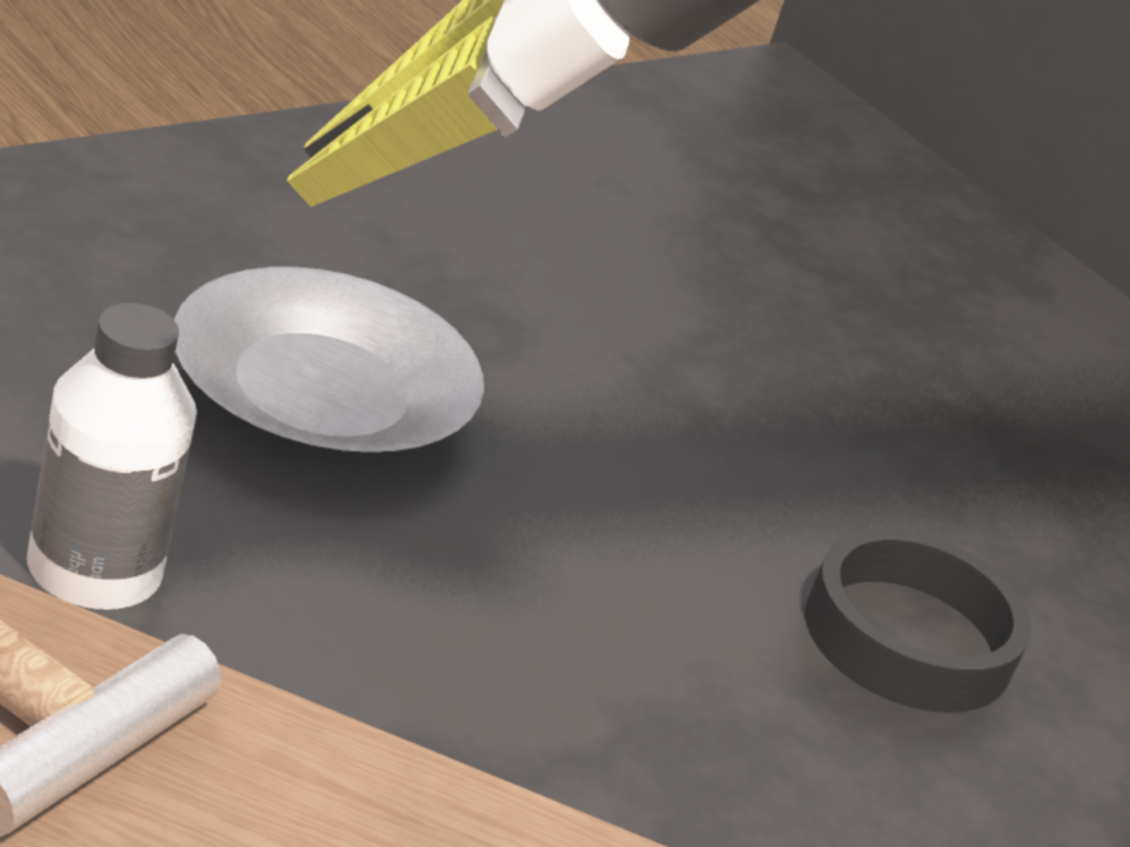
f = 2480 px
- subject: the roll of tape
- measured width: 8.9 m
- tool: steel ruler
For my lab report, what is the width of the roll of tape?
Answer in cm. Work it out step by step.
8.9 m can't be right, so I'll go by the picture.
Depth: about 103.1 cm
Edges: (815, 577), (1016, 663)
Apparent size = sqrt((1016 - 815)^2 + (663 - 577)^2) = 219 px
Real size = depth * apparent size / focal length = 103.1 * 219 / 2480 = 9.1 cm
